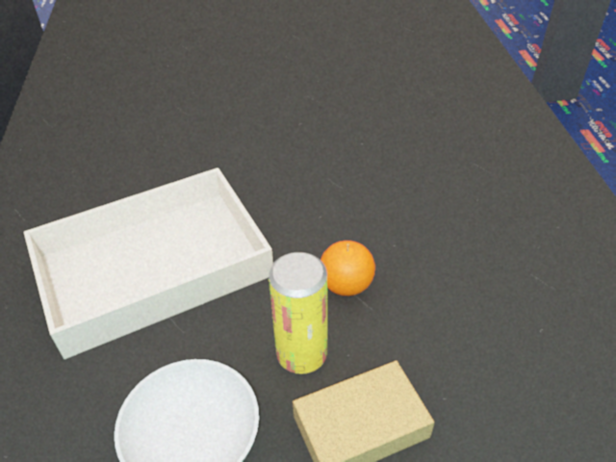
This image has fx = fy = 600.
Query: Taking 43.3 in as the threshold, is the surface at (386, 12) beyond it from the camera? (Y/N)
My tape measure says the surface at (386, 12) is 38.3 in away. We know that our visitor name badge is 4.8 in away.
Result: N.
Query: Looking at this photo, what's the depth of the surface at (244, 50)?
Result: 35.1 in.
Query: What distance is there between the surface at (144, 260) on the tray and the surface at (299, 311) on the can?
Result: 8.8 in.
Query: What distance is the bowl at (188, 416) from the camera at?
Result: 18.6 in.
